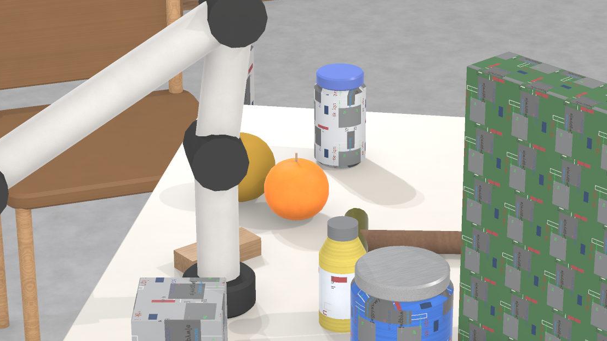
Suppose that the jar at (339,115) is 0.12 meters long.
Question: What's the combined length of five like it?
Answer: 0.6 meters

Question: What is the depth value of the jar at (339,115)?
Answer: Around 1.99 meters

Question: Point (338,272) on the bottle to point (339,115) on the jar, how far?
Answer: Around 0.38 meters

